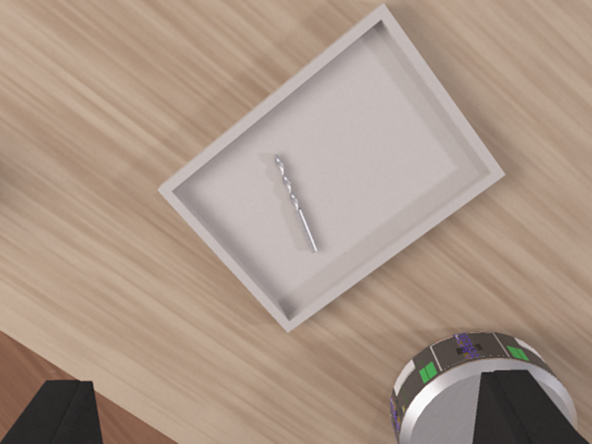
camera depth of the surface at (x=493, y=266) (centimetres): 30
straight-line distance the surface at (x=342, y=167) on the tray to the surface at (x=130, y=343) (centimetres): 14
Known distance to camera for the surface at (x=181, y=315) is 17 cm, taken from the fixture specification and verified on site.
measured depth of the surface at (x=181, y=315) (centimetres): 17
